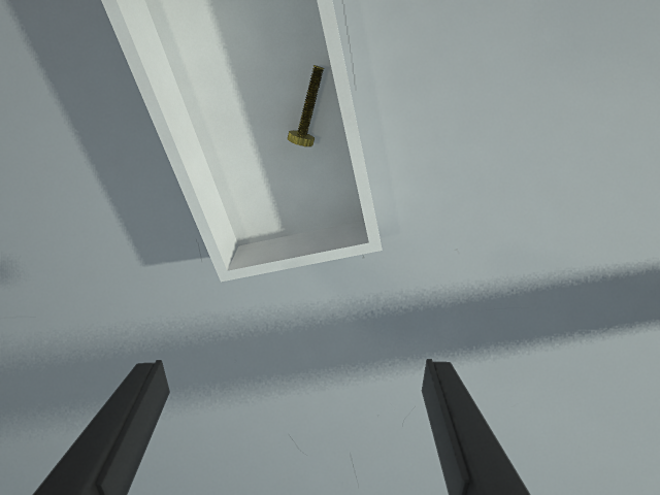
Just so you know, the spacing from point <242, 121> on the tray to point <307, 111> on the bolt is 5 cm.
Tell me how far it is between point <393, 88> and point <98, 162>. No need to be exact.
23 cm.
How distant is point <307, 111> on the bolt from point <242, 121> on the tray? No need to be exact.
5 cm.
